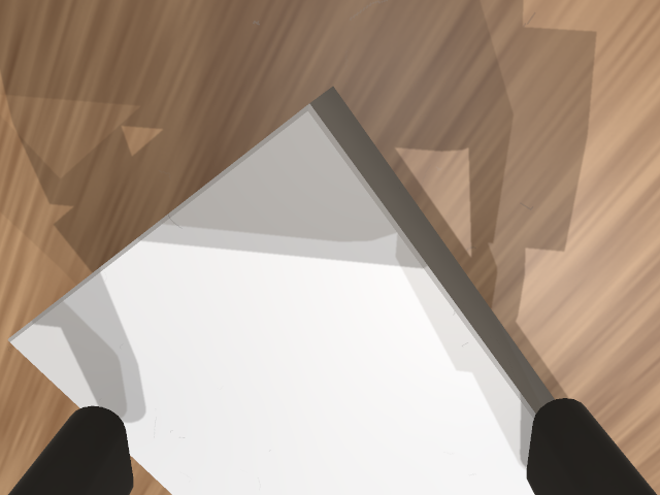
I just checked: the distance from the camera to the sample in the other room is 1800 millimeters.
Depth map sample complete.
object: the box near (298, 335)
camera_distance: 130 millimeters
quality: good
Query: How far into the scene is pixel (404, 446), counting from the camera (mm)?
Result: The camera is 140 millimeters from pixel (404, 446).
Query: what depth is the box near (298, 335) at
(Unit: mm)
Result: That's given as 130 millimeters.
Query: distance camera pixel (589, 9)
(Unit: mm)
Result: Depth: 131 millimeters.
